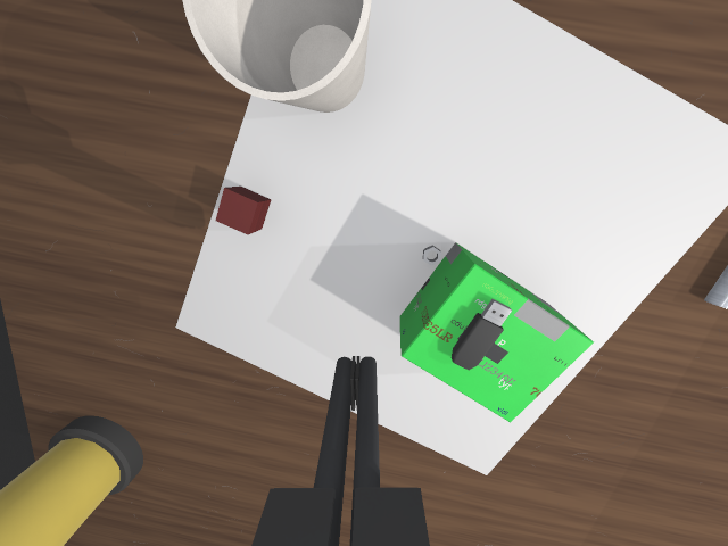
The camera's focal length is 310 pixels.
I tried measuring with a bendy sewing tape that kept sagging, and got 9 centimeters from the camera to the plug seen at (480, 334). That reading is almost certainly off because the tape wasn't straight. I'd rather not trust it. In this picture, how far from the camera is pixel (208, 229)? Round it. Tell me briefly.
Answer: I'd say 25 centimeters.
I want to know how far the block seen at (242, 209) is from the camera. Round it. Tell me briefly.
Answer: Roughly 22 centimeters from the viewpoint.
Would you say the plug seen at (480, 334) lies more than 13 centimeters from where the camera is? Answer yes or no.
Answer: Yes.
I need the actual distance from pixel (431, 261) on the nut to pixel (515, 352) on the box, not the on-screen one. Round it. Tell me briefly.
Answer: 8 centimeters or so.
